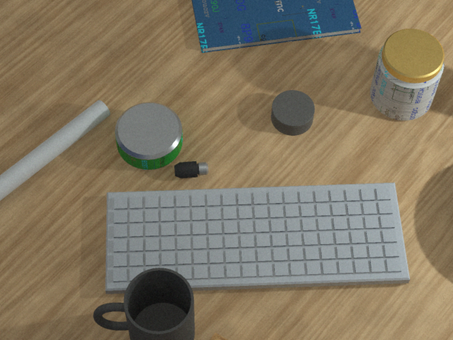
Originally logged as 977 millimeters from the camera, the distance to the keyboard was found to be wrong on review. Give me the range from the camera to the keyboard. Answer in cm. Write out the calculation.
Actual size ≈ 35.6 cm
Opposite edges: (106, 243), (402, 232)
Apparent size = sqrt((402 - 106)^2 + (243 - 232)^2) = 296 px
Focal length ≈ 1000 px
Depth = focal length * actual size / apparent size = 1000 * 35.6 / 296 = 120.3 cm
